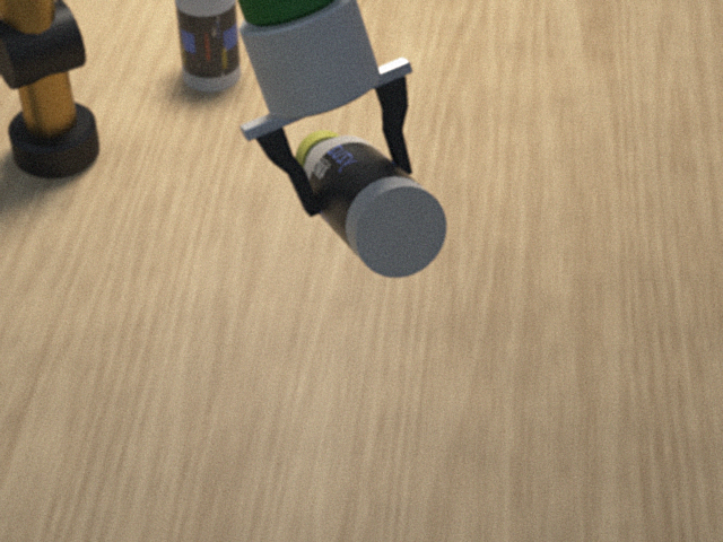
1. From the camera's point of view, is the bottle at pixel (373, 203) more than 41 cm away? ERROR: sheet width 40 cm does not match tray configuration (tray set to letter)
yes
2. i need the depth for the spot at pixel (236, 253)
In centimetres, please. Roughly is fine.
111 cm
